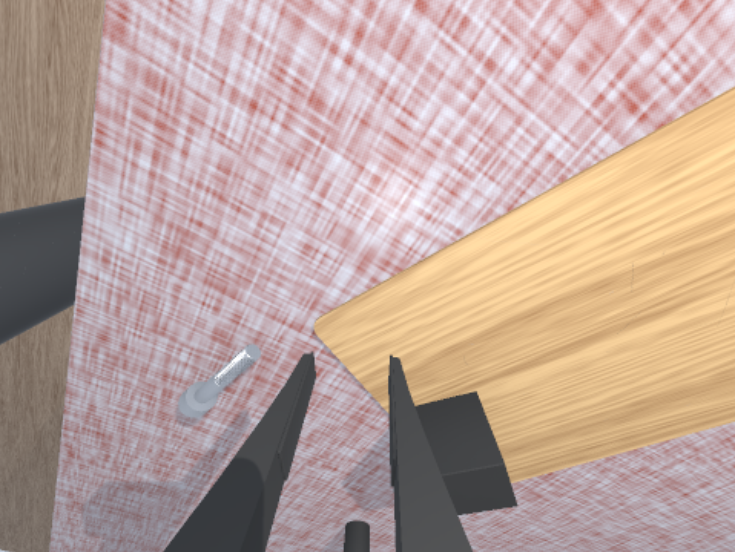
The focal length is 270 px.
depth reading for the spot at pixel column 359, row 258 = 16.1 cm
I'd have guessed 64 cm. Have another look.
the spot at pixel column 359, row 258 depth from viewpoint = 16.1 cm
